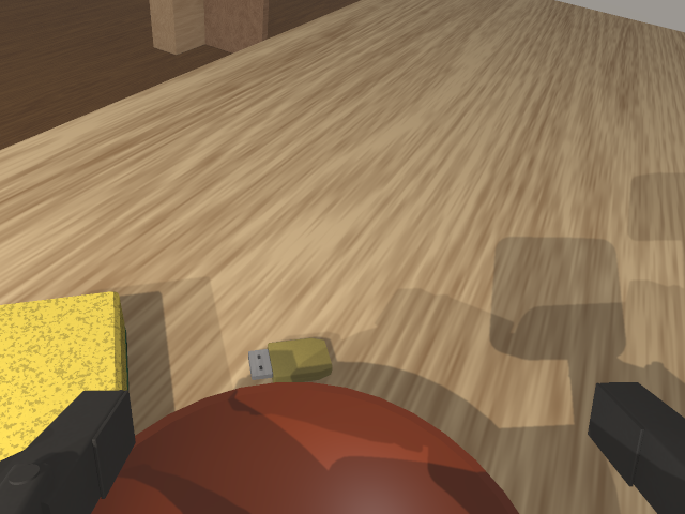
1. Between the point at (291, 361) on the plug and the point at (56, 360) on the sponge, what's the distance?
roughly 3.6 in
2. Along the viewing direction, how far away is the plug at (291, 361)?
roughly 9 in
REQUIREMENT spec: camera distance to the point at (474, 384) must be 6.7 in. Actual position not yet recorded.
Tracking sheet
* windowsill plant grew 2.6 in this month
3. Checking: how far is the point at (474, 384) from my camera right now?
roughly 9.5 in
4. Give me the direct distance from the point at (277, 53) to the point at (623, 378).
roughly 17.7 in
